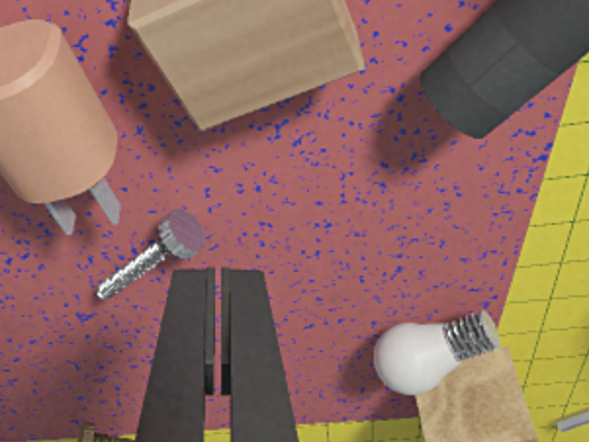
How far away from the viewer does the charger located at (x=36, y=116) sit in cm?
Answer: It's 14.4 centimeters away.
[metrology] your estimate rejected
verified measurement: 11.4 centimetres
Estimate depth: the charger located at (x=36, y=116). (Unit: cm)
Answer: The camera is 11.4 centimeters from the charger located at (x=36, y=116).
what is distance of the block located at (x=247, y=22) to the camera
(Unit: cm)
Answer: The depth is 11.3 centimeters.
